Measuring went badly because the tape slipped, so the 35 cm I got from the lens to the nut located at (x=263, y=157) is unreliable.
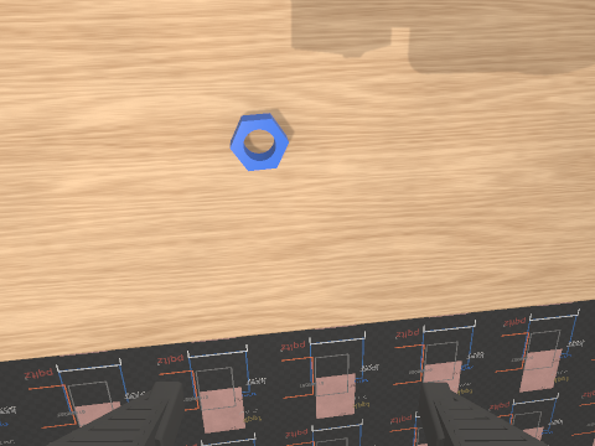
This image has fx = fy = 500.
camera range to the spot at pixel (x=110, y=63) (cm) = 36
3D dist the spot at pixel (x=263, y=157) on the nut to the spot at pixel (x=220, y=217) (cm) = 7
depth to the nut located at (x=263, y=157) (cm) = 39
